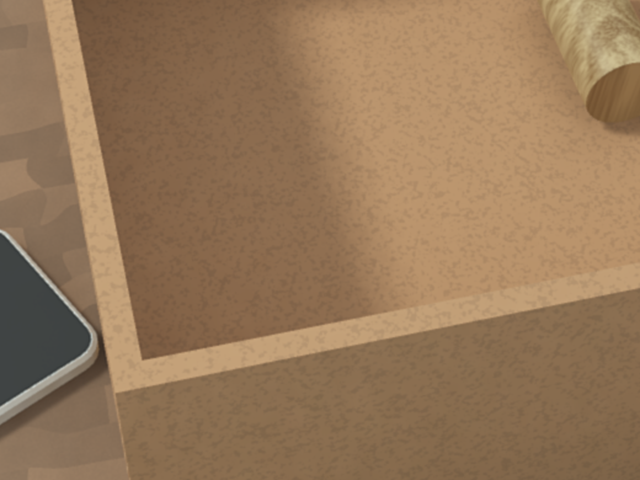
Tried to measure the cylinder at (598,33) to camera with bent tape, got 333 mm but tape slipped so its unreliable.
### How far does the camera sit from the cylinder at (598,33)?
About 675 mm from the camera.

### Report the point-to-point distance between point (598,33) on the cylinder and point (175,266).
Somewhere around 194 mm.

